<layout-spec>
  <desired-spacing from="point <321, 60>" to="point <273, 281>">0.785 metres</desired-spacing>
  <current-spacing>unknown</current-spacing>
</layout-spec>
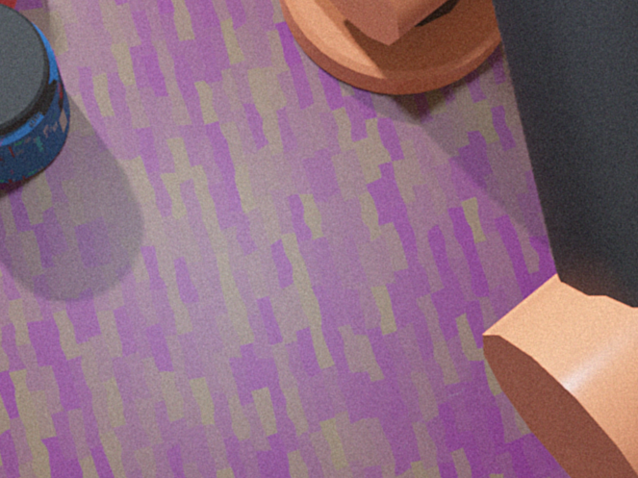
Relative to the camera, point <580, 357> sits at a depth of 0.669 metres.
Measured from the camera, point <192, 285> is 1.006 metres away.
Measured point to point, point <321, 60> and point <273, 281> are 0.131 metres apart.
